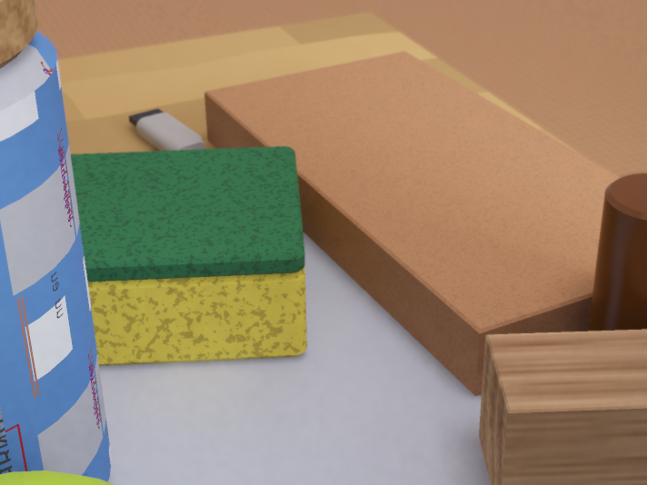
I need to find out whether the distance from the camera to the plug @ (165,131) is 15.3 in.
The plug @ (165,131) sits 18.1 in from the camera.
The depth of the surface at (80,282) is 9.8 in.
